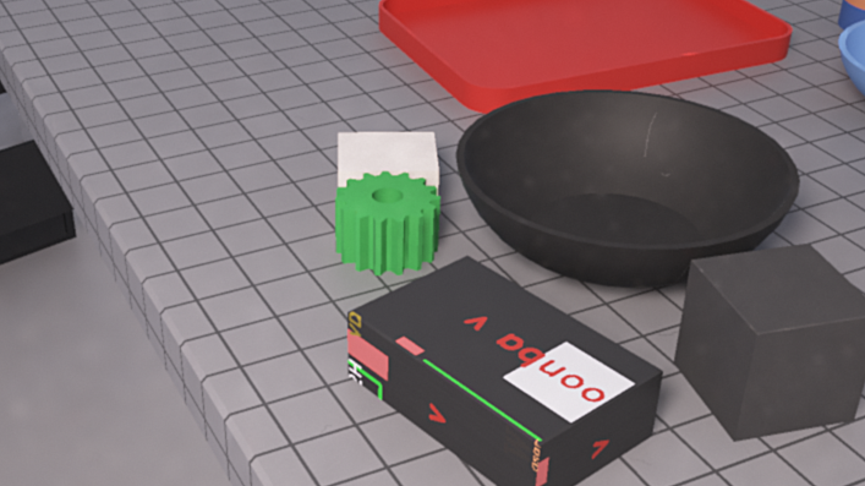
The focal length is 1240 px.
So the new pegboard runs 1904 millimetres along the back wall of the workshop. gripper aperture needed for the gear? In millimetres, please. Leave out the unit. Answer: 39
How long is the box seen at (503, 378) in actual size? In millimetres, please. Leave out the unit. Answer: 90
